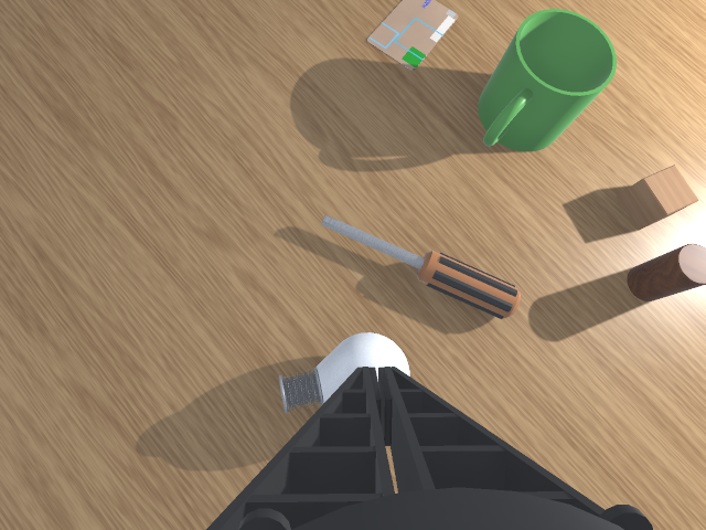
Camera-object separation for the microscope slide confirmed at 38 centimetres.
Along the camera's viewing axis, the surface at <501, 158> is 42.1 centimetres out.
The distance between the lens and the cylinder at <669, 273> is 35.3 centimetres.
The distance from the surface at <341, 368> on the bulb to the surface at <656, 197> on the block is 29.6 centimetres.
